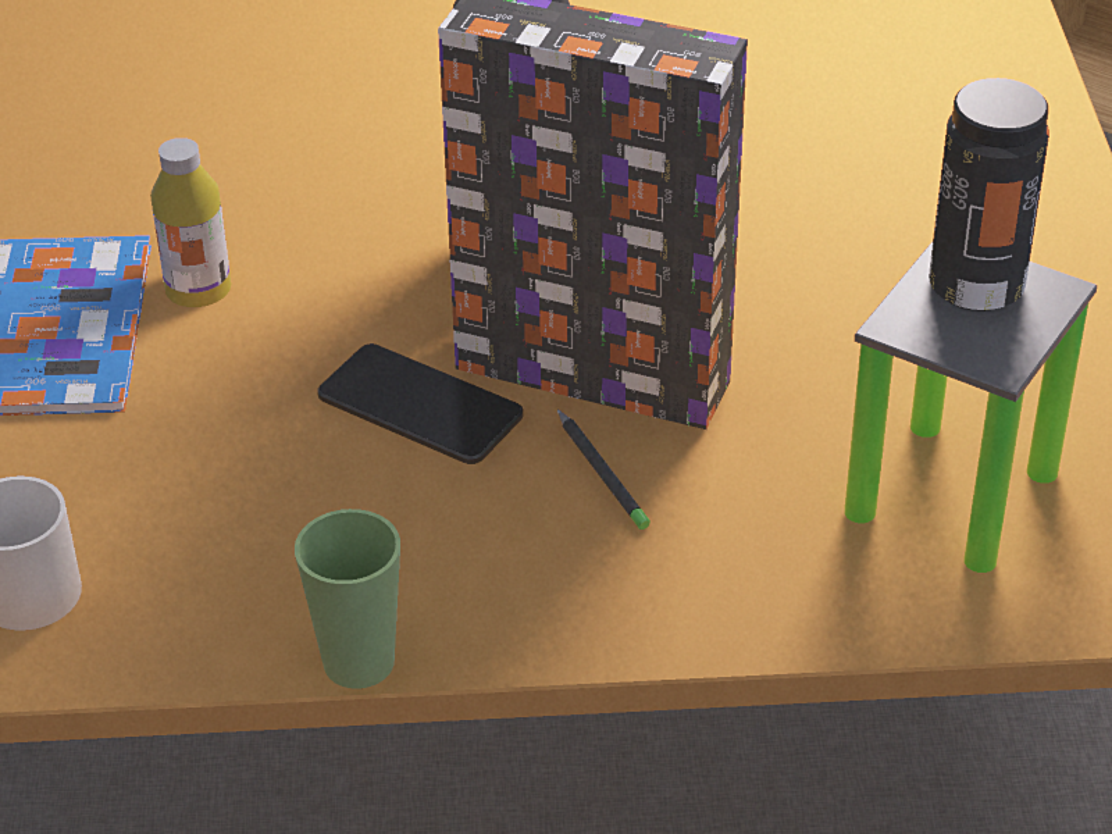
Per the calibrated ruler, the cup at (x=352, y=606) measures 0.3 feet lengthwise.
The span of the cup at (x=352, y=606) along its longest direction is 0.3 feet.
